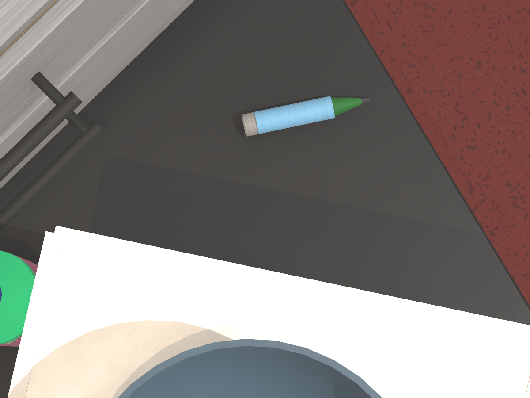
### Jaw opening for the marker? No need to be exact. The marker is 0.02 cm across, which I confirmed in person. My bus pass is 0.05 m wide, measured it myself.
It looks closer to 0.02 m, so I'd double-check that 0.02 cm.

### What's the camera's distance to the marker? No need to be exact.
roughly 1.1 m

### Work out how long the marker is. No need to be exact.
roughly 0.1 m

